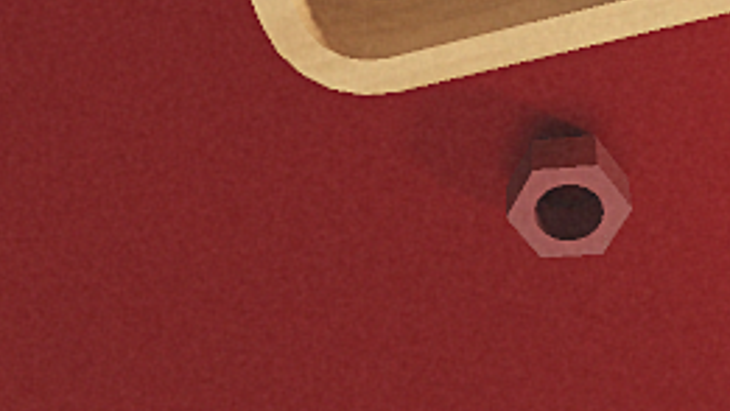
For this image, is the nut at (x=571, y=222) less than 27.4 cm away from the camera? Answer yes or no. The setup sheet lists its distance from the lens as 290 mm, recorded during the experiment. No
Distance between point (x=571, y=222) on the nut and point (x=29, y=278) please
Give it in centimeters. 15 cm
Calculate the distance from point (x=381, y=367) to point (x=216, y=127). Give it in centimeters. Straight line: 8.8 cm.
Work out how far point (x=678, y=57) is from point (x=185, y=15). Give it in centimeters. I get 11.4 cm.
